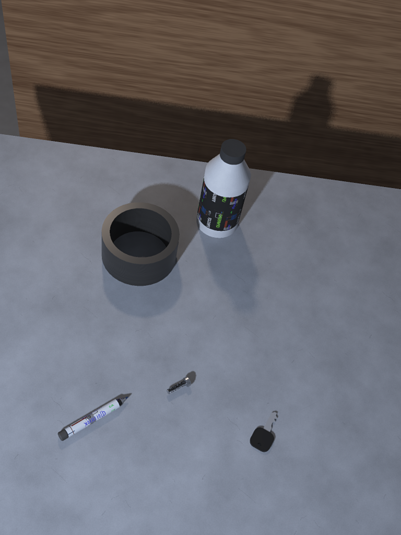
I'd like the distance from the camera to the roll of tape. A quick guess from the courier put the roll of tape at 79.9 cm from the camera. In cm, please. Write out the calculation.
Real span: about 9.2 cm
Opposite edges: (102, 244), (177, 244)
Span in pixels = 177 - 102 = 75 px
Focal length: about 660 px
Distance from the camera = focal length * real span / span in pixels = 660 * 9.2 / 75 = 81.0 cm
